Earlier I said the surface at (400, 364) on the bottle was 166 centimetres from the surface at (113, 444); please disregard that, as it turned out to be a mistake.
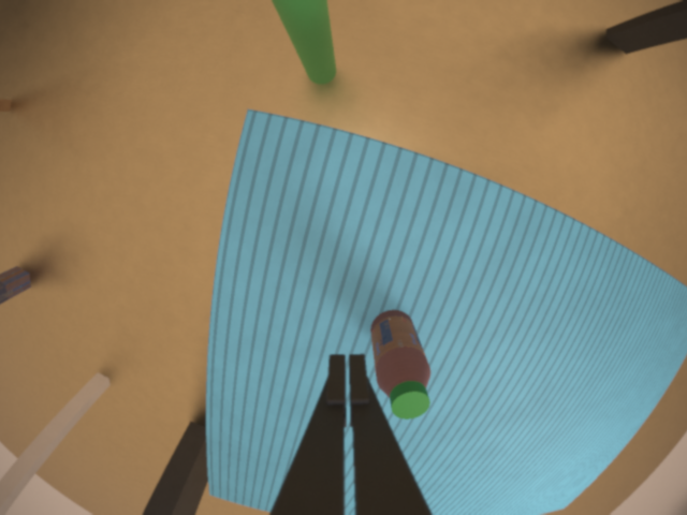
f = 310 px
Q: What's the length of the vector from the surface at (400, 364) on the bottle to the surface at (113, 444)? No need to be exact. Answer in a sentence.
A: That's roughly 229 centimetres.
